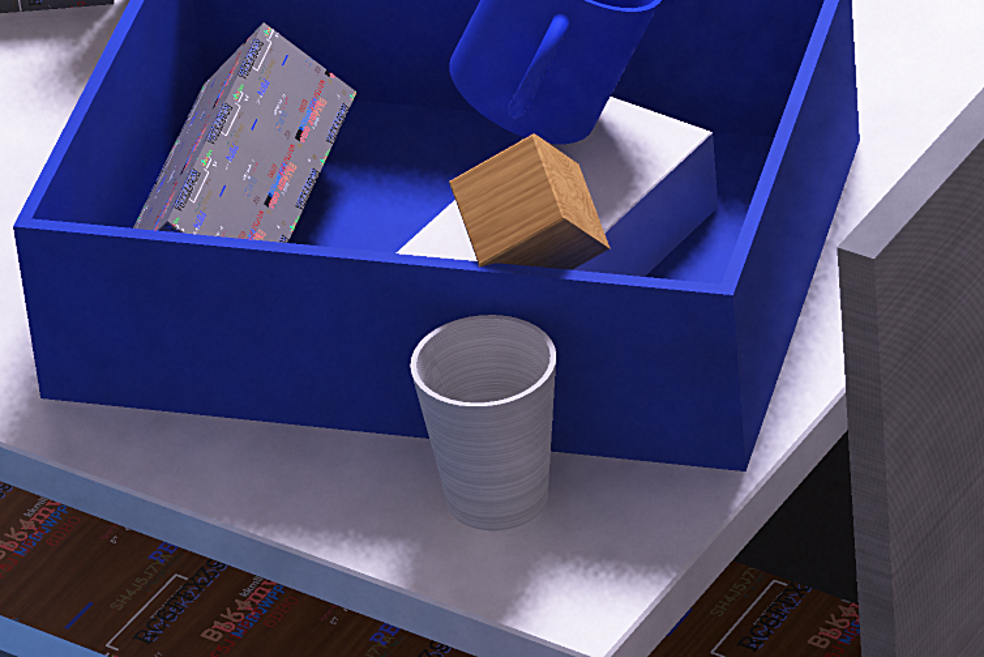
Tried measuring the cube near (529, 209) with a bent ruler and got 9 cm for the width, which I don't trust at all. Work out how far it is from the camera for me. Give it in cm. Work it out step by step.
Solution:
Physical span ≈ 7.1 cm
Edges: (467, 234), (586, 189)
Span in the image = √((586 - 467)² + (234 - 189)²) = 127 px
Focal length ≈ 5960 px
Depth = focal length × physical span / span in the image = 5960 × 7.1 / 127 = 333.2 cm
